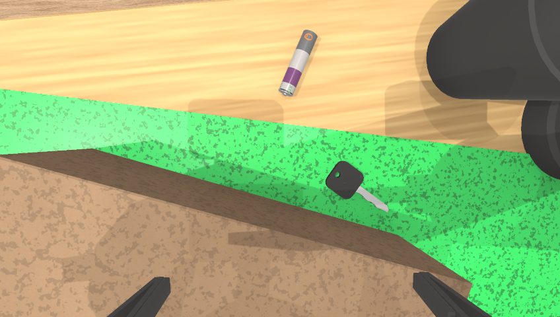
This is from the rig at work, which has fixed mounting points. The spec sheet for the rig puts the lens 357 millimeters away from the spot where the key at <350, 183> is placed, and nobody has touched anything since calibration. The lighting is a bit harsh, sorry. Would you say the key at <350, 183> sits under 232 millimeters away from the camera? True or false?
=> False
